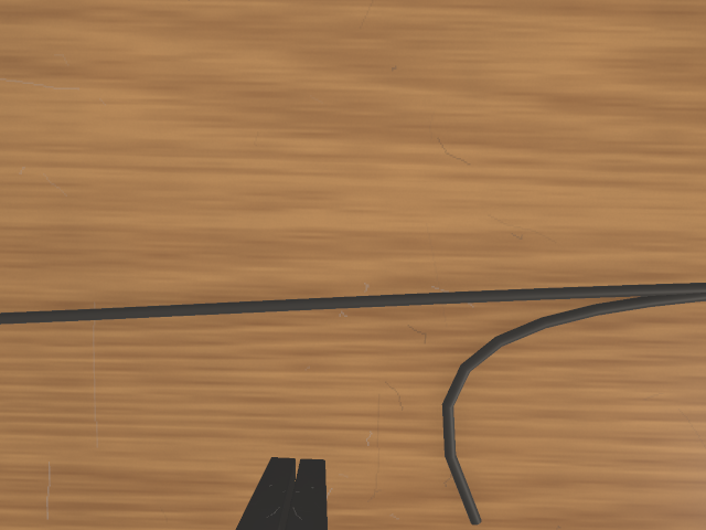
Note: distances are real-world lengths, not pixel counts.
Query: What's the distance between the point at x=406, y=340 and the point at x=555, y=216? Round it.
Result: Approximately 3 in
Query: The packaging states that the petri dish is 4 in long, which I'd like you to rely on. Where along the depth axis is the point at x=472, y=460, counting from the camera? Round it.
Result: Approximately 9 in
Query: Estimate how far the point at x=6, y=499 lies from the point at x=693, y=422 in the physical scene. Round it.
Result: Approximately 12 in
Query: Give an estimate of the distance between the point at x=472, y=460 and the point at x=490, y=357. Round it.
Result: Approximately 2 in
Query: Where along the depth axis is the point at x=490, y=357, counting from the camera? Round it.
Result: Approximately 9 in
